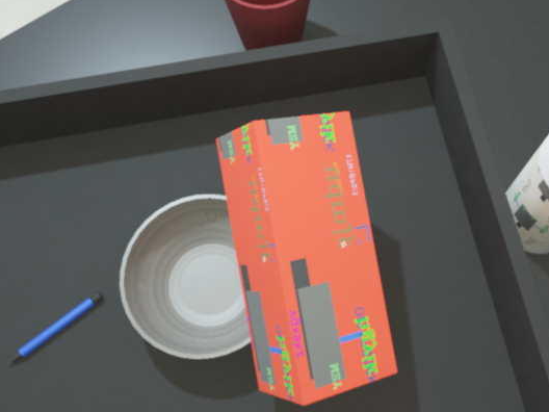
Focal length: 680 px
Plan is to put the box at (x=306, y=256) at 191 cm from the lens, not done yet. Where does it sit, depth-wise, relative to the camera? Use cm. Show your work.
Actual size: about 18.4 cm
Edges: (280, 119), (331, 395)
Size in pixels = sqrt((331 - 280)^2 + (395 - 119)^2) = 281 px
Depth = focal length * actual size / size in pixels = 680 * 18.4 / 281 = 44.5 cm
